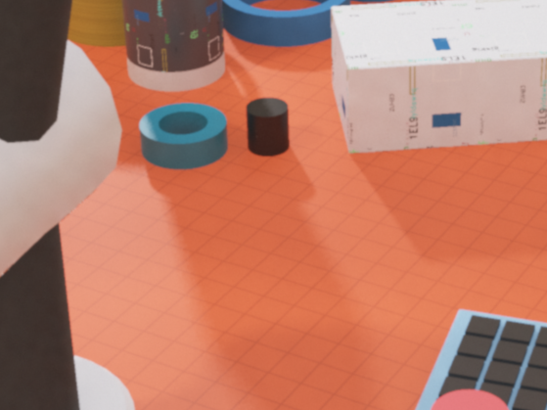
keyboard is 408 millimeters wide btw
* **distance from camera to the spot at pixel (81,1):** 1234 millimeters
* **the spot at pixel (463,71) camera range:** 1075 millimeters
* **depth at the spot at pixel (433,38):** 1101 millimeters
